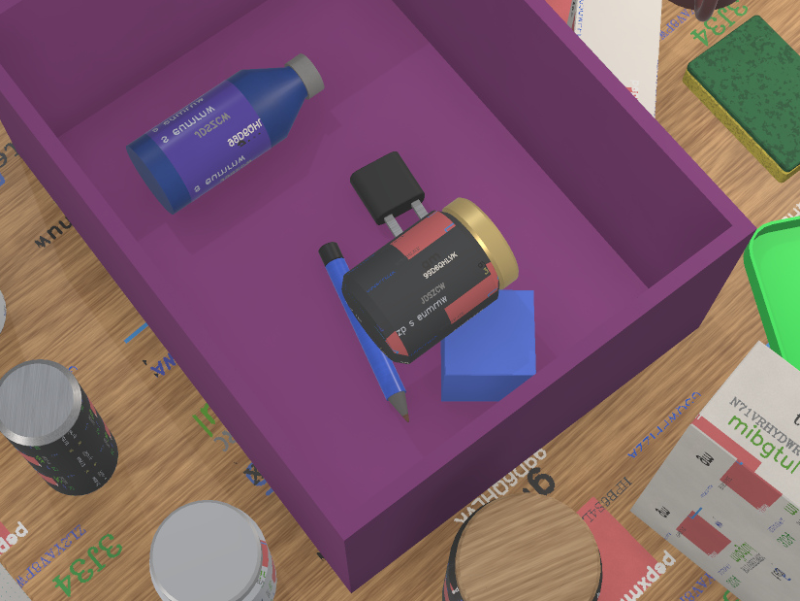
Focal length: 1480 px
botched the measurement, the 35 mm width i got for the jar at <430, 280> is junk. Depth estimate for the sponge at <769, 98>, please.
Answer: 1050 mm
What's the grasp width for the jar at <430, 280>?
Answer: 67 mm
